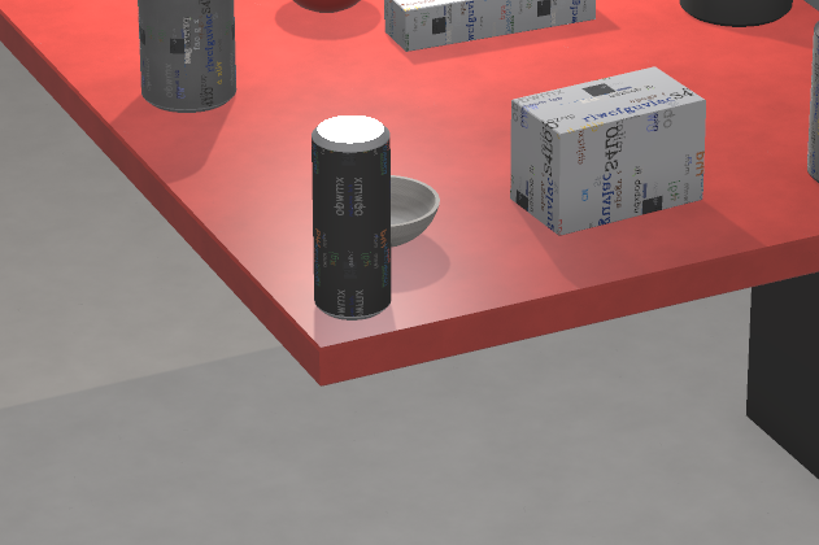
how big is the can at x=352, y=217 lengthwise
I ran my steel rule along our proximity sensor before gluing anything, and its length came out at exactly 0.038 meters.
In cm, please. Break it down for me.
Distance from the camera: about 238.6 cm
Endpoints: (350, 116), (352, 319)
Span in pixels = sqrt((352 - 350)^2 + (319 - 116)^2) = 203 px
Focal length: about 3510 px
Actual span = distance from the camera * span in pixels / focal length = 238.6 * 203 / 3510 = 13.8 cm
